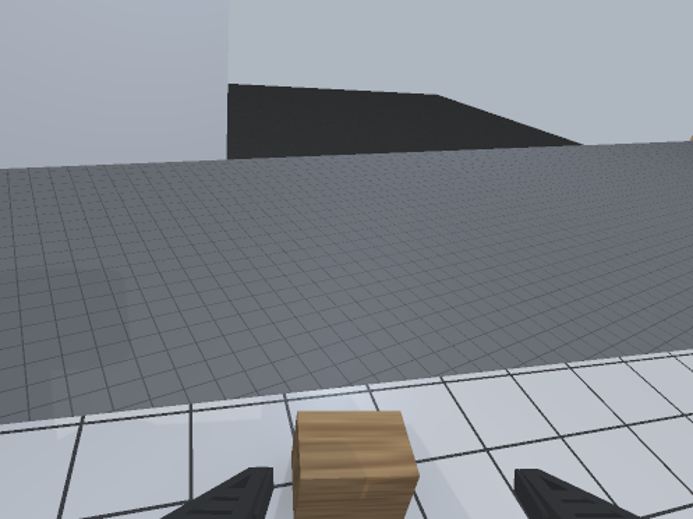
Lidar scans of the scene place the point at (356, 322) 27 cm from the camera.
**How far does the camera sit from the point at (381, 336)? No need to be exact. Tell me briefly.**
Depth: 26 cm.

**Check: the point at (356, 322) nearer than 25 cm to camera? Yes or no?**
No

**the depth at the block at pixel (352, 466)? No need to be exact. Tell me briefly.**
The camera is 15 cm from the block at pixel (352, 466).

